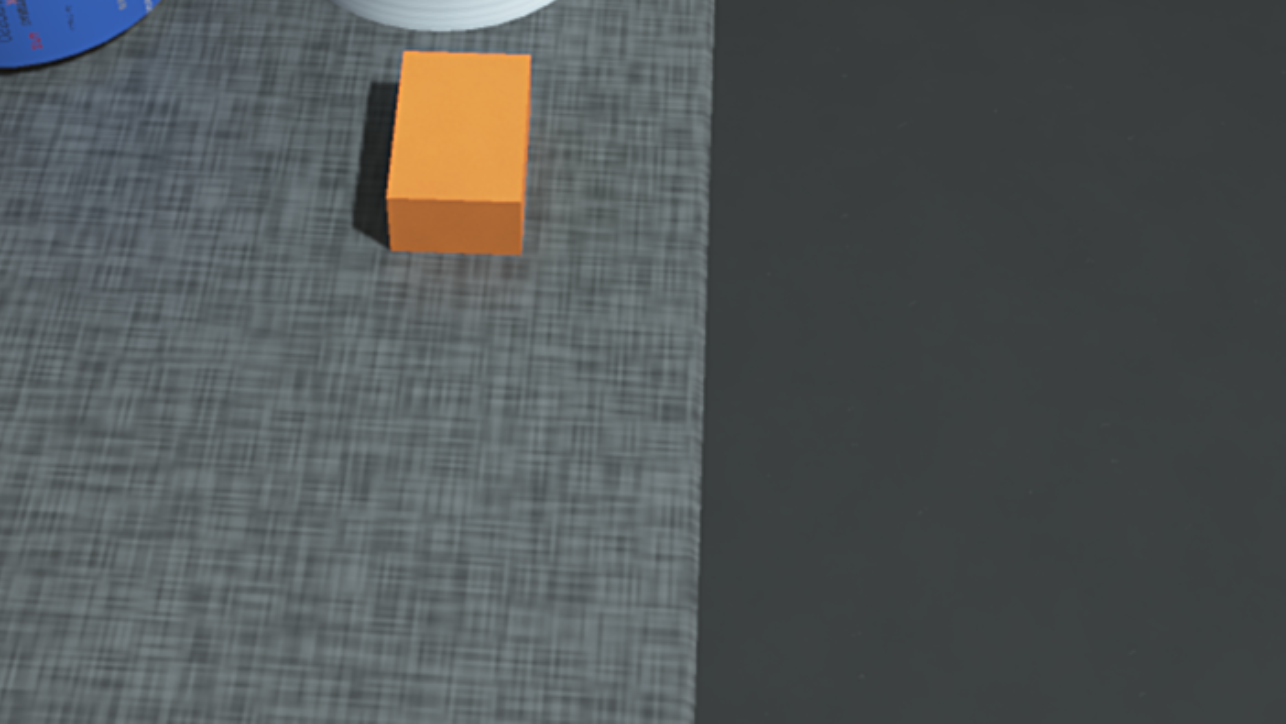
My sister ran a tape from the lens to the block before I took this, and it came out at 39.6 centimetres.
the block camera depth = 39.6 centimetres
